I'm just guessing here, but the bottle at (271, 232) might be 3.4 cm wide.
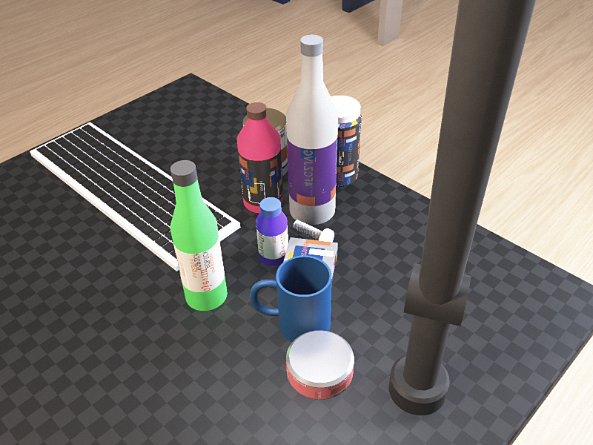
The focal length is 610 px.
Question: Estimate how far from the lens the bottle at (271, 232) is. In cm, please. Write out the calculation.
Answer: Real size ≈ 4.4 cm
Edge pixels: (257, 232), (287, 231)
Size in pixels = √((287 - 257)² + (232 - 231)²) = 30 px
Depth = focal length · real size / size in pixels = 610 · 4.4 / 30 = 89.5 cm
